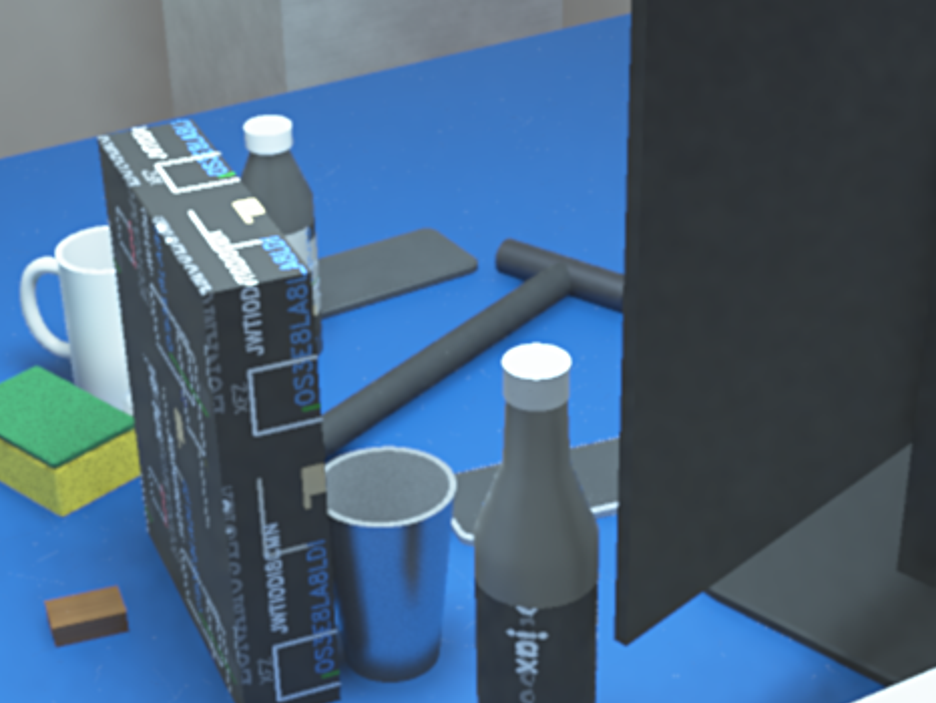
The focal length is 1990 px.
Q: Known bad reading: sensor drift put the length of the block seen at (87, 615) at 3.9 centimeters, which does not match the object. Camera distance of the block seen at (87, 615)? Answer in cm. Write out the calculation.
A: Actual size ≈ 4.2 cm
Edges: (48, 624), (123, 608)
Size in pixels = sqrt((123 - 48)^2 + (624 - 608)^2) = 77 px
Distance = focal length * actual size / size in pixels = 1990 * 4.2 / 77 = 108.5 cm
